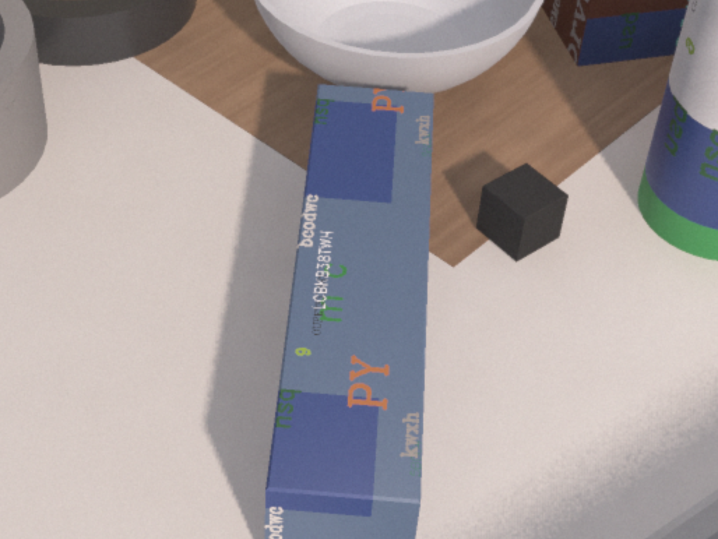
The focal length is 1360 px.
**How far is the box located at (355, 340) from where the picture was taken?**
16.2 inches

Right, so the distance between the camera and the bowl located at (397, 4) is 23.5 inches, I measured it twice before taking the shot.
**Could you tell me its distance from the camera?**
23.5 inches

